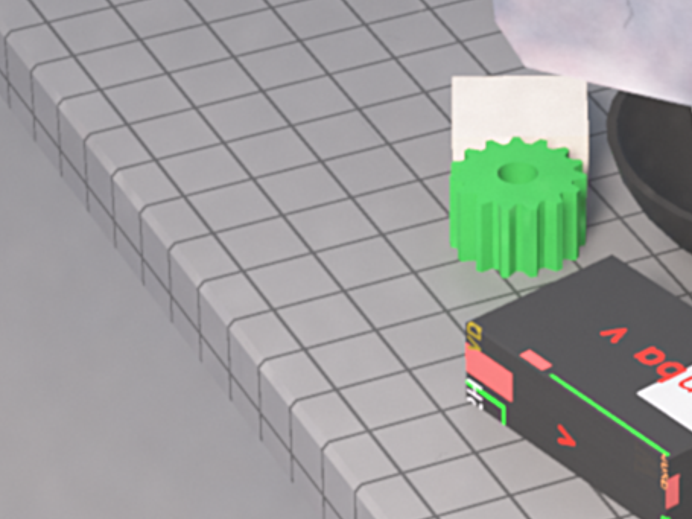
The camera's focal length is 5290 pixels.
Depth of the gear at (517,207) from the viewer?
5 ft
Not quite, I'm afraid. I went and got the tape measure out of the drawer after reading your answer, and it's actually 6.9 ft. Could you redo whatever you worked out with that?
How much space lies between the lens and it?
6.9 ft
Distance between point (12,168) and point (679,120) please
7.6 ft
